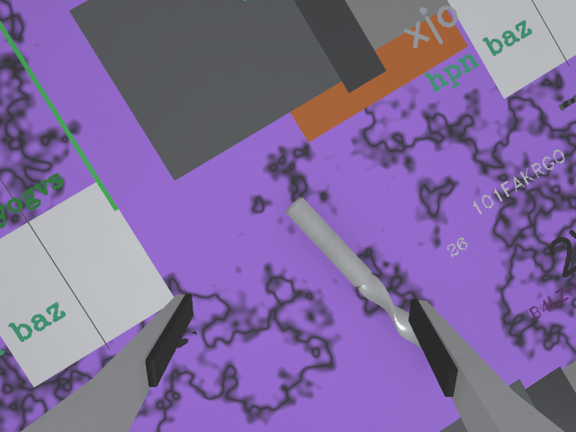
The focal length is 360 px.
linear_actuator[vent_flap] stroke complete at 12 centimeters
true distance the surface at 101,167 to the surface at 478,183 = 17 centimeters
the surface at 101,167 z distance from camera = 16 centimeters
